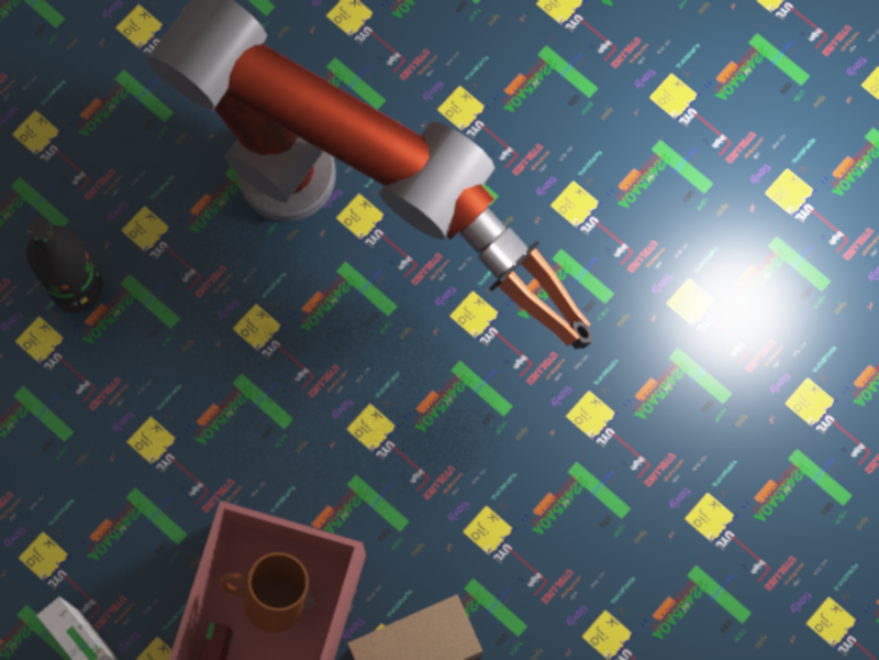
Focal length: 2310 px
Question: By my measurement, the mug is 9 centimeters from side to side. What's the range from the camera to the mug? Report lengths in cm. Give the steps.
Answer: True size ≈ 9.0 cm (given)
Edge pixels: (245, 607), (307, 577)
Apparent size = √((307 − 245)² + (607 − 577)²) = 69 px
Distance from the camera = focal length × true size / apparent size = 2310 × 9.0 / 69 = 301.3 cm
